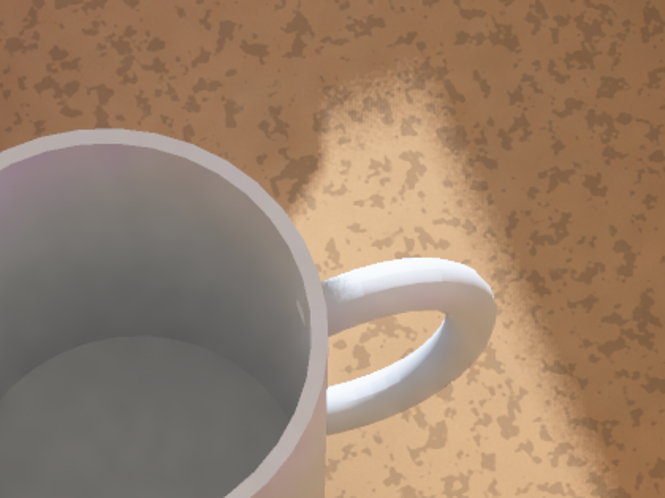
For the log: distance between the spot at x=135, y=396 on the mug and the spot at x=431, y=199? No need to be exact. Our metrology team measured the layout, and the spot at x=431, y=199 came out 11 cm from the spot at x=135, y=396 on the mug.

11 cm.

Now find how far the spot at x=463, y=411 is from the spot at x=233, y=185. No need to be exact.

16 cm.

